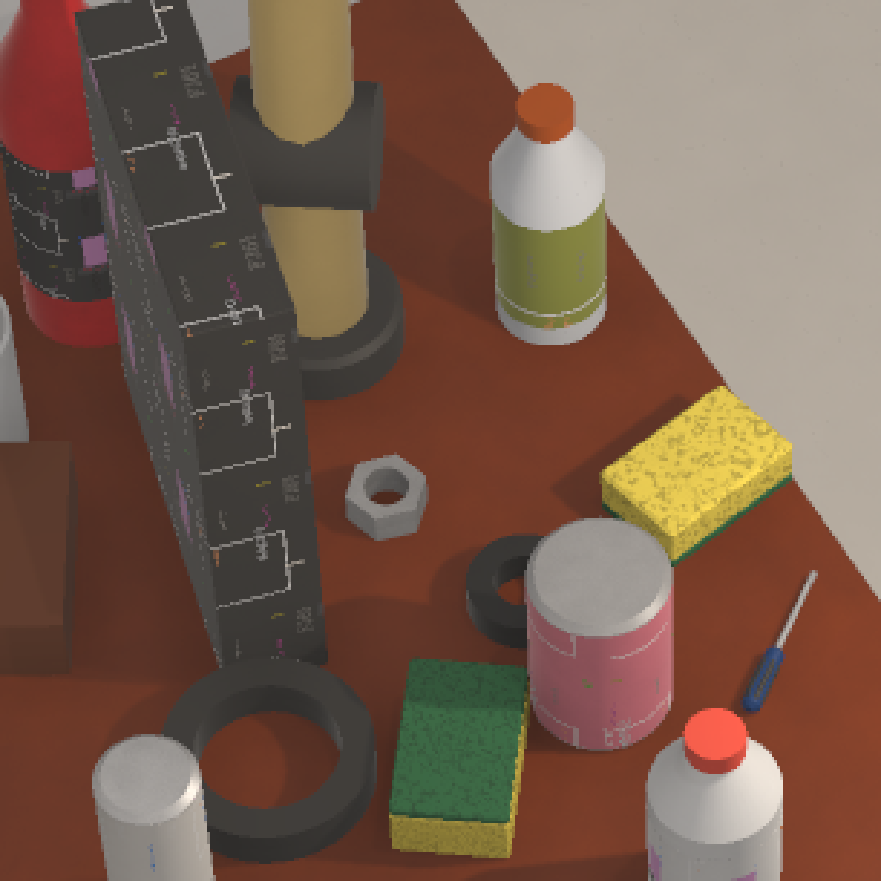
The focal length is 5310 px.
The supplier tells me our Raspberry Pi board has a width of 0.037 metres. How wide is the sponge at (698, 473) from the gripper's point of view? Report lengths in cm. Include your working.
Depth ≈ 280.7 cm
Opposite edges: (662, 429), (730, 522)
Apparent size = sqrt((730 - 662)^2 + (522 - 429)^2) = 115 px
True size = depth * apparent size / focal length = 280.7 * 115 / 5310 = 6.1 cm
